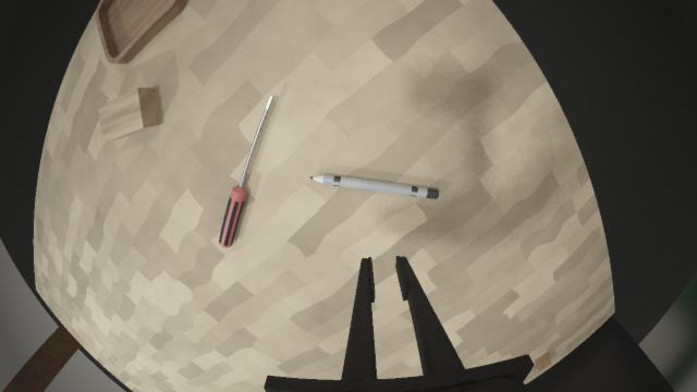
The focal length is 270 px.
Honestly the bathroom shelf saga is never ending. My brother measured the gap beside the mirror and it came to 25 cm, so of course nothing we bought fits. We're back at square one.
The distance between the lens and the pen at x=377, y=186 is 19 cm.
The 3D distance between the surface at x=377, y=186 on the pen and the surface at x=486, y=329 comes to 22 cm.
